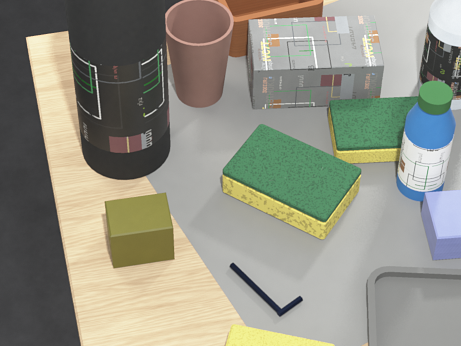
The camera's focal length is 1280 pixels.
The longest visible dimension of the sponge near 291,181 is 11.7 centimetres.
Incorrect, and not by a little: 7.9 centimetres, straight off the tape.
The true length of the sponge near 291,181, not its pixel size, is 7.9 centimetres.
